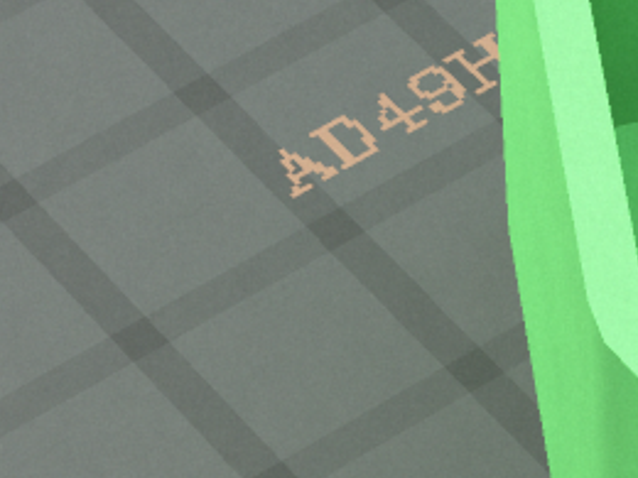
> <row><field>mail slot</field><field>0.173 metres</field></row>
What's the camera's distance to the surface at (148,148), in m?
approx. 0.657 metres
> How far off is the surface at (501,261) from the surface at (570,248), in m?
approx. 0.095 metres
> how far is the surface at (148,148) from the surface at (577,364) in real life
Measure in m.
approx. 0.111 metres
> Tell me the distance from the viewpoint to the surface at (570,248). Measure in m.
approx. 0.548 metres
